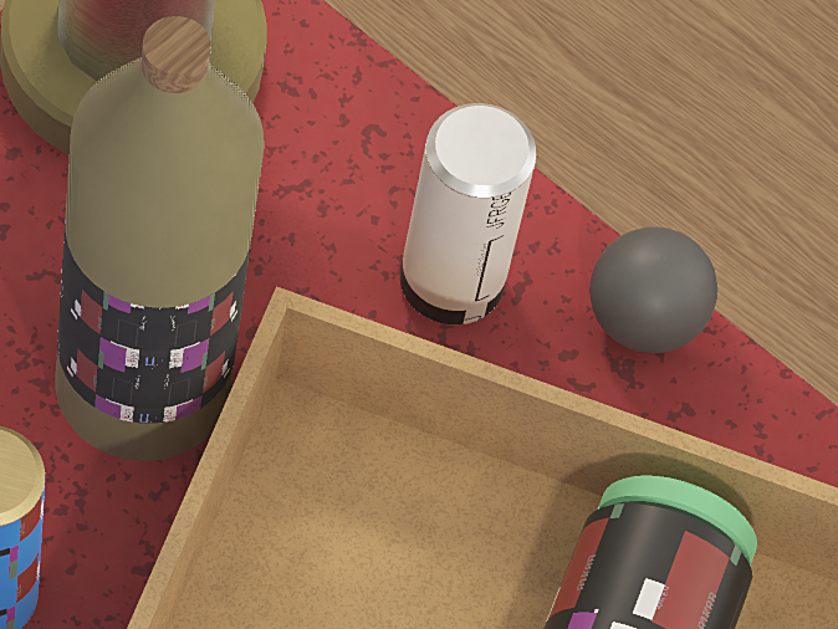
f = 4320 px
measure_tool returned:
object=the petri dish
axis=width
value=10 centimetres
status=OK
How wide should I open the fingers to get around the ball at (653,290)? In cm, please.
about 6 centimetres
